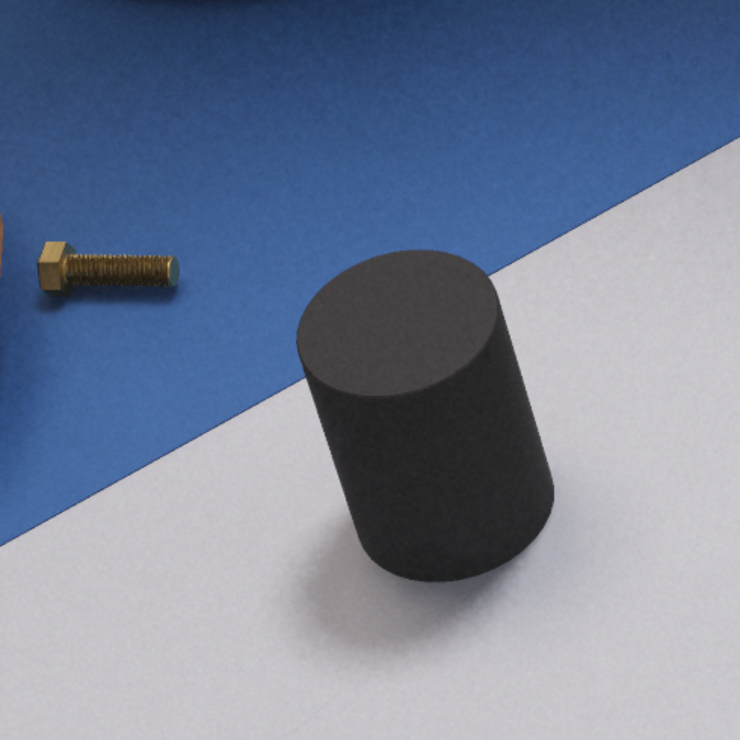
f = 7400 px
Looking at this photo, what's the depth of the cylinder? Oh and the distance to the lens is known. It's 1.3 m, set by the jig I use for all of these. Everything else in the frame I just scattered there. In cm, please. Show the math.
Depth: about 130.0 cm (as stated)
So the depth is 130.0 cm.
